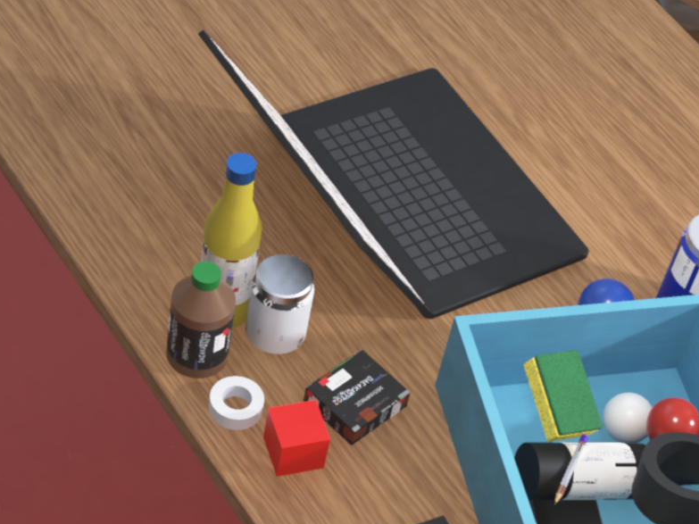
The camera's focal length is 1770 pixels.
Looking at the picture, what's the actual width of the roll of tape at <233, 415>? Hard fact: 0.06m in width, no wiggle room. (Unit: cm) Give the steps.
Actual span ≈ 6.0 cm (from the question)
Answer: 6.0 cm
